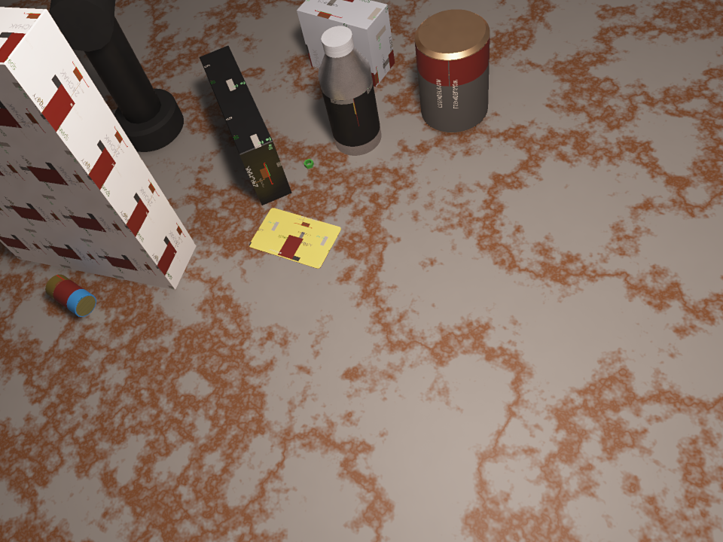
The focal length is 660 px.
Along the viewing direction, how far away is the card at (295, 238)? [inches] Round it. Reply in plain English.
The camera is 27 inches from the card at (295, 238).
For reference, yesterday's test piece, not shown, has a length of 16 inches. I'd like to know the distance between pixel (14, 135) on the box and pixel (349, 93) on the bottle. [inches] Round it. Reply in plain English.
The distance is about 12 inches.
